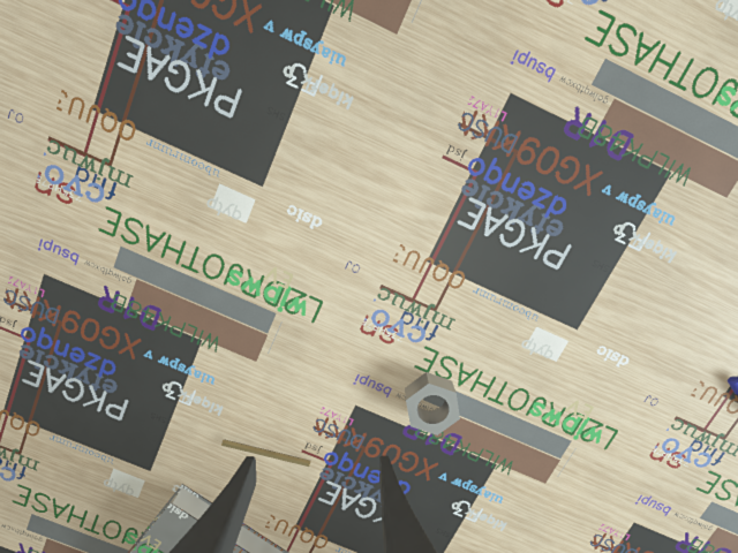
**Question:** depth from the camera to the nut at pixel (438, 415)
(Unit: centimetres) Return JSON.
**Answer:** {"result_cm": 31.1}

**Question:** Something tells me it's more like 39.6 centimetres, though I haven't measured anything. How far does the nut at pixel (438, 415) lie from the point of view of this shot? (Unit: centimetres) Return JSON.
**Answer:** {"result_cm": 31.1}

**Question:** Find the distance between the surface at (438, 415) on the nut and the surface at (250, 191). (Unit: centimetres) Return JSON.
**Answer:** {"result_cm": 18.7}

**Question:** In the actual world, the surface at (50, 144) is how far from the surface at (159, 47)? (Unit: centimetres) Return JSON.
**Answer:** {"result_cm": 8.9}

